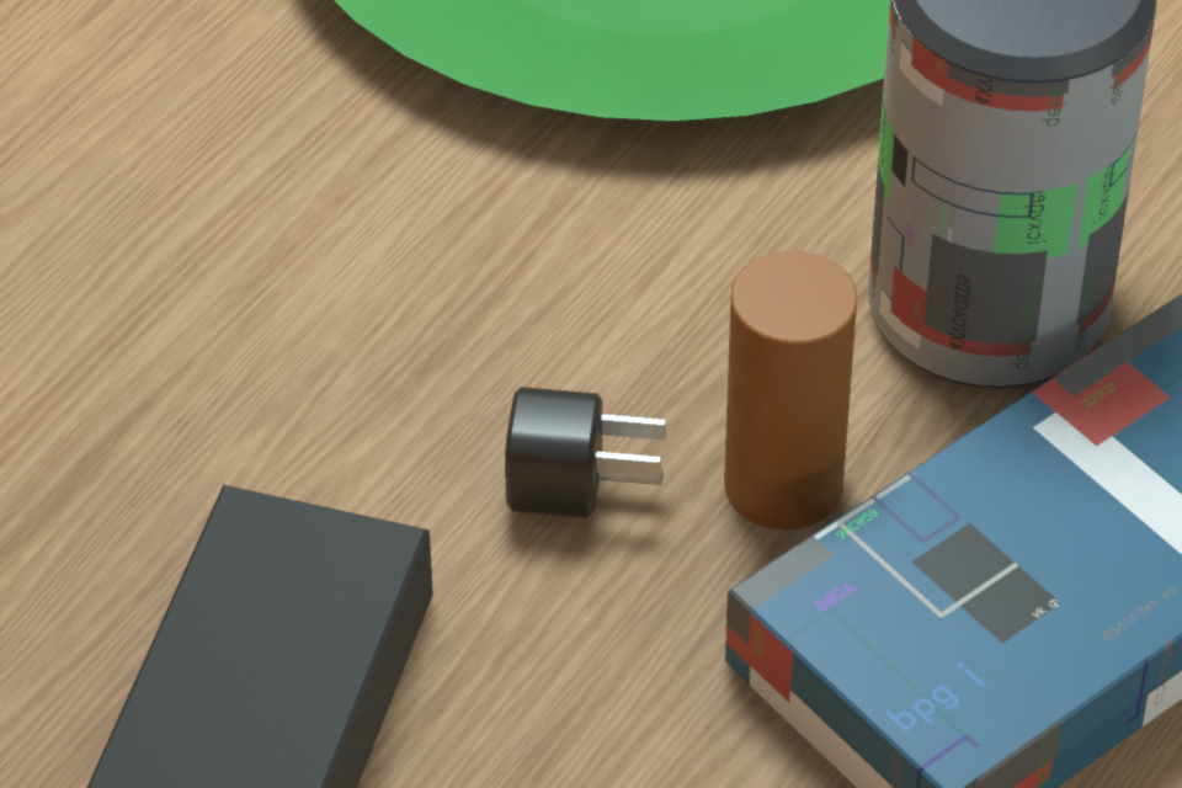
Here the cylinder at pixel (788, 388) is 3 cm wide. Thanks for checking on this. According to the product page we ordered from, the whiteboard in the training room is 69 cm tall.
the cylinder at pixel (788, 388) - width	3 cm
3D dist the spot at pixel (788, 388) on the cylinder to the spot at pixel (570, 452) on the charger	6 cm
